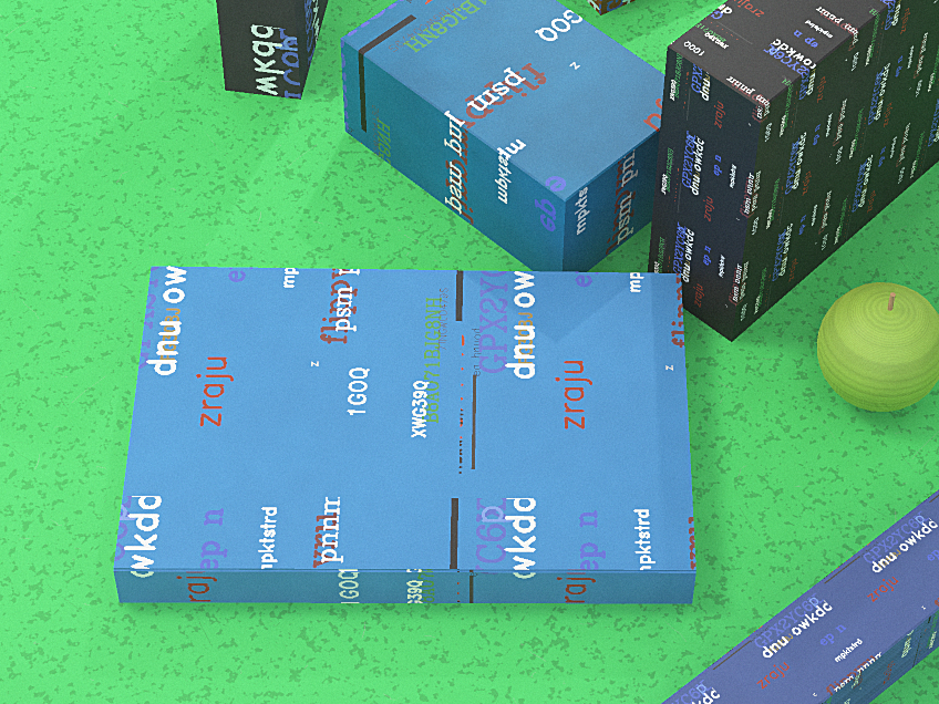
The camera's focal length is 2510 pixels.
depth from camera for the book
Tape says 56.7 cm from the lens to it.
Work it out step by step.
Distance = 56.7 cm (as stated)
No estimate is needed, so the answer is 56.7 cm.
